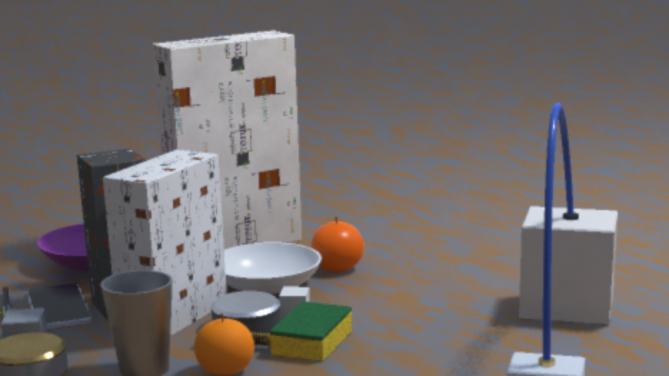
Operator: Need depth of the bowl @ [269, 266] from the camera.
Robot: 1.71 metres
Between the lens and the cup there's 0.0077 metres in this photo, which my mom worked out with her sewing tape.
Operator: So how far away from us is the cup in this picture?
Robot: Roughly 1.35 metres. The 0.0077 metres figure must have the wrong number or unit.
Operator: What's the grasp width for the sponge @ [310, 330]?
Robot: 0.09 metres
